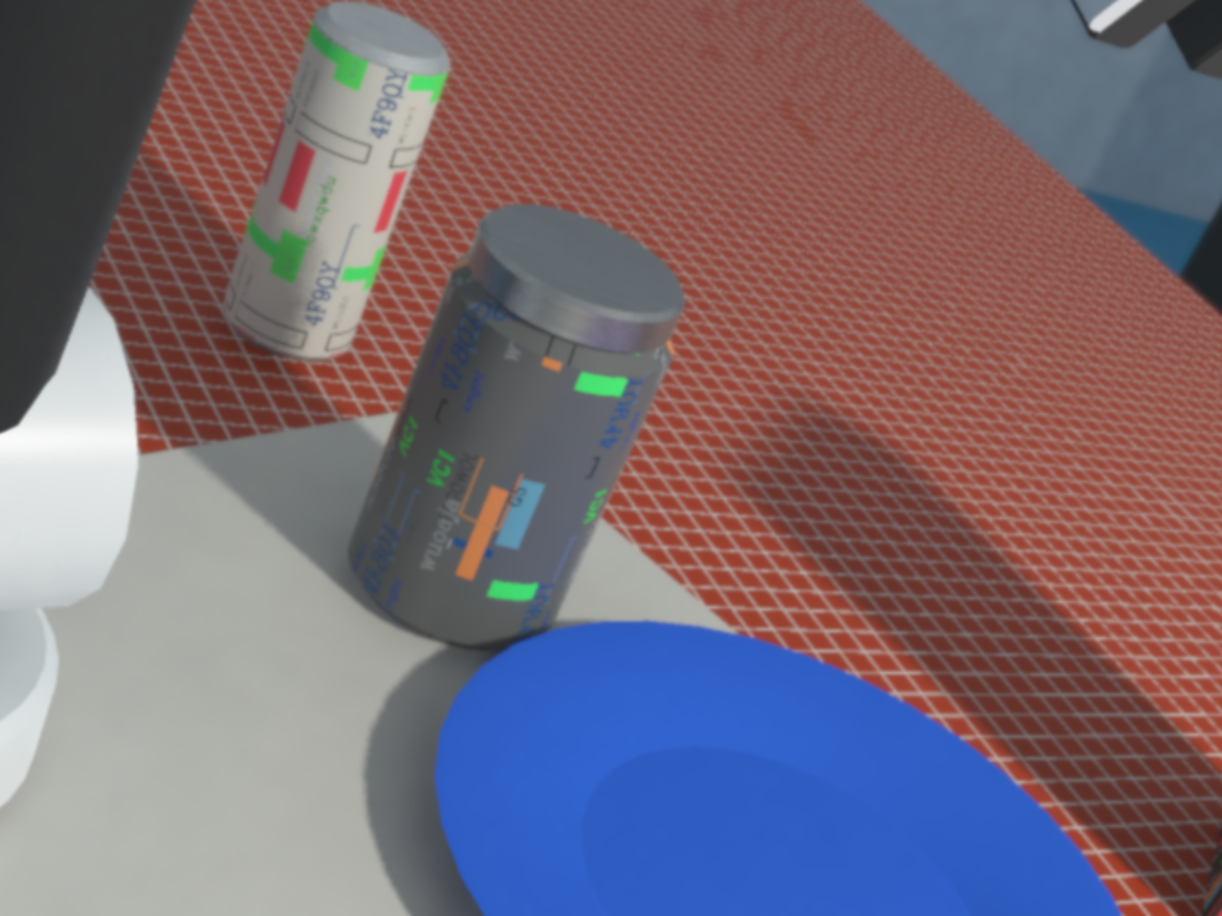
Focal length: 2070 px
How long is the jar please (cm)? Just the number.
14.8
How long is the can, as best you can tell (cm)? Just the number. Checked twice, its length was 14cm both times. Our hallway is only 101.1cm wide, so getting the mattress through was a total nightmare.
14
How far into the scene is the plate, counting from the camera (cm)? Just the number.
65.5
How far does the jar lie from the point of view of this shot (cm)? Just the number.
65
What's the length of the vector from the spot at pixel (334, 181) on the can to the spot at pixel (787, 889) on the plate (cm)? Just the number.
32.2
